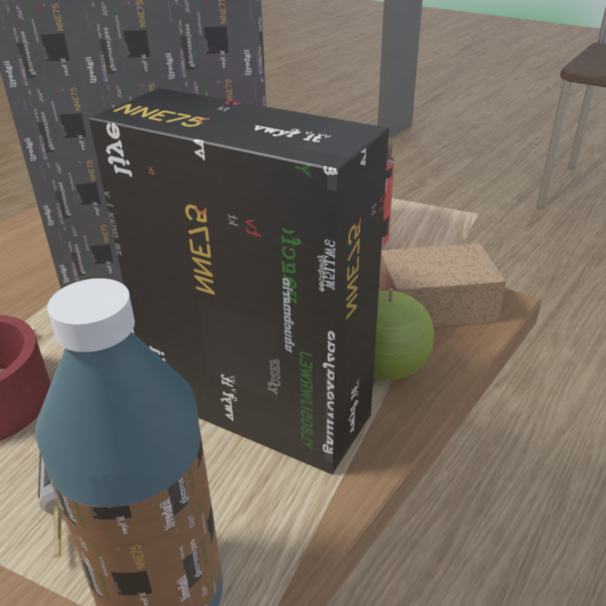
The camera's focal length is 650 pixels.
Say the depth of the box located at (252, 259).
Around 358 millimeters
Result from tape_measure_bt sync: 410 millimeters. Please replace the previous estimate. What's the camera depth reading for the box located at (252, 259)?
410 millimeters
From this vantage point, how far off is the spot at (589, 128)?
Around 3225 millimeters
